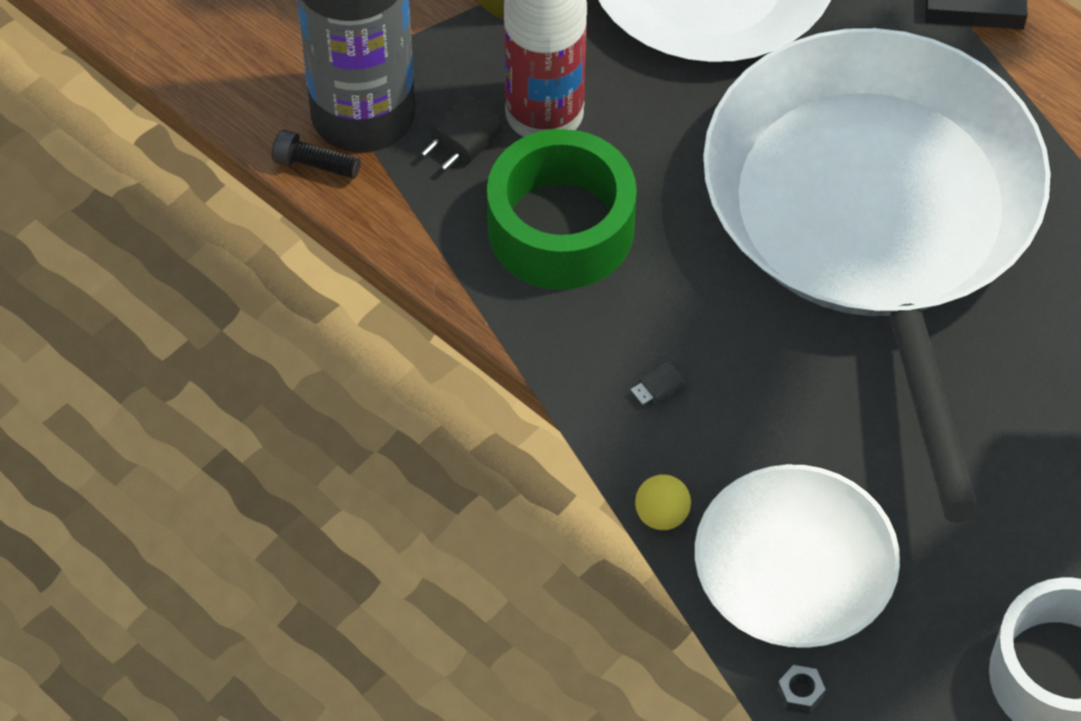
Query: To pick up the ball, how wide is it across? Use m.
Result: 0.04 m
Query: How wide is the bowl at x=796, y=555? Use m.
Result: 0.13 m
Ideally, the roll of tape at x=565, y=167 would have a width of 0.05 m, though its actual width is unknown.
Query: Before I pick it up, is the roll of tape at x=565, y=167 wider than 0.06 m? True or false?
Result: True
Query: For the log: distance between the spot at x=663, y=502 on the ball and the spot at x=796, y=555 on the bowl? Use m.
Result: 0.1 m
